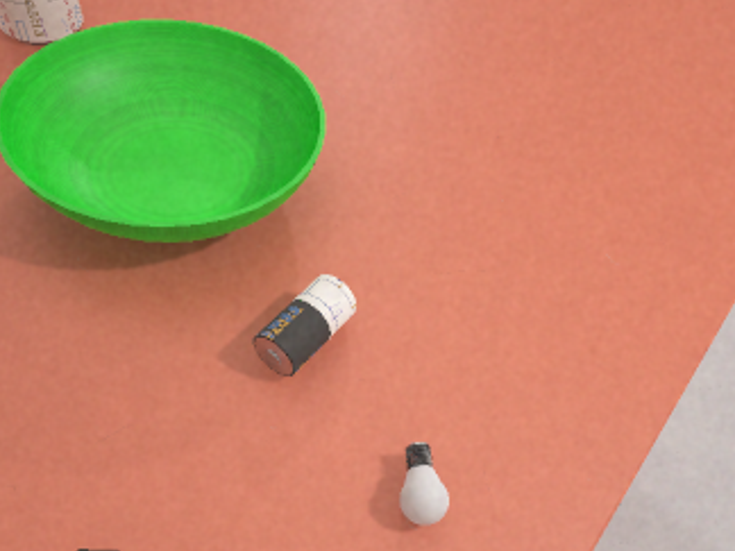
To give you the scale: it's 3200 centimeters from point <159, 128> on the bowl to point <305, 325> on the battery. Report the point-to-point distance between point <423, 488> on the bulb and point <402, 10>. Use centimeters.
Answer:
40.9 centimeters
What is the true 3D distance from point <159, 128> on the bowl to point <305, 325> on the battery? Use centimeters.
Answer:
3200 centimeters can't be right. It looks like about 18.3 centimeters.
